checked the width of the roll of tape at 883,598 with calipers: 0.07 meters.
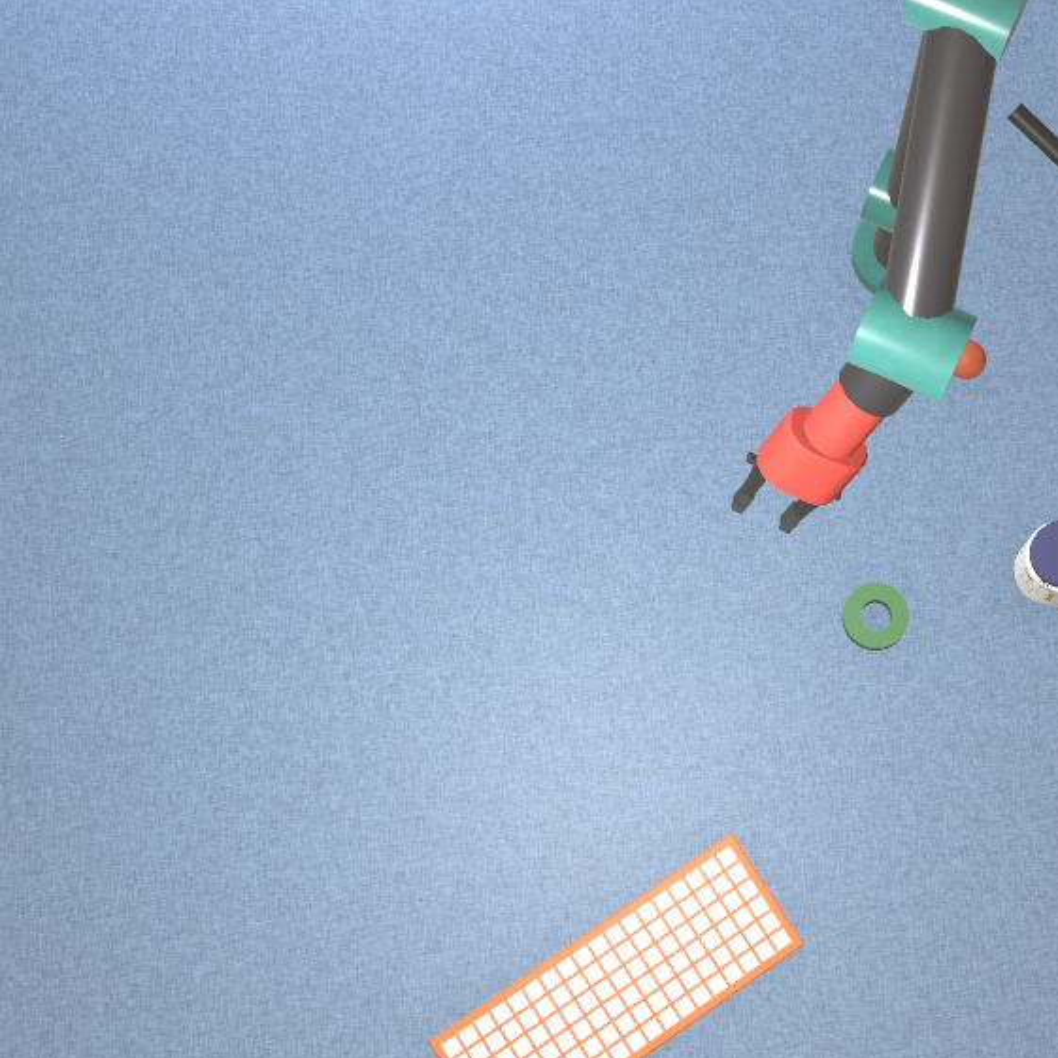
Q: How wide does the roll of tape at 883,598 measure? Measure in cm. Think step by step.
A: Actual size = 7.0 cm (given)
So the width is 7.0 cm.
